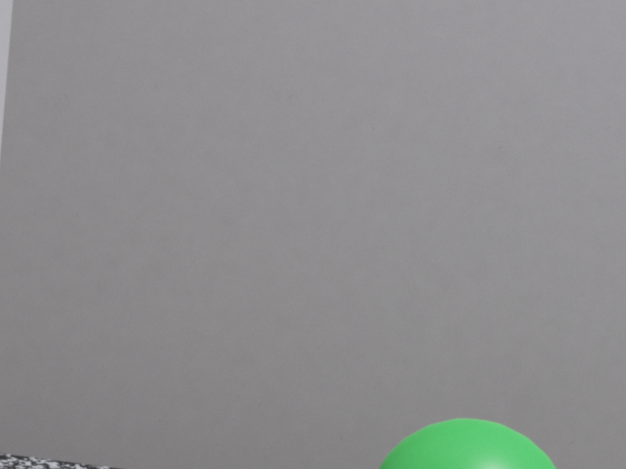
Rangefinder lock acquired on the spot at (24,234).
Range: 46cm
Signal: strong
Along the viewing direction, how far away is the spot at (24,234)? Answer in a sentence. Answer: The spot at (24,234) has a depth from the camera of 46cm.
